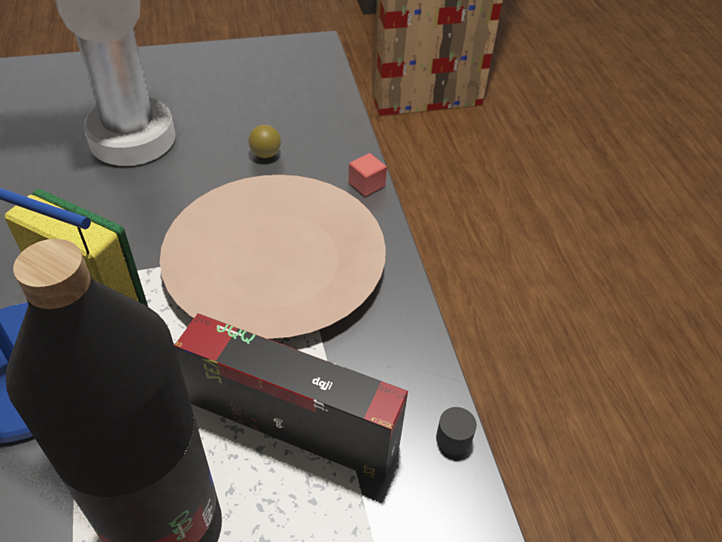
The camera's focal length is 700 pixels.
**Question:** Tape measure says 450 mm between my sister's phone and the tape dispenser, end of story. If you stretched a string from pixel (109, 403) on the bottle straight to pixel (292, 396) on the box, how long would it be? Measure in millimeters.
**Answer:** It's about 206 mm.

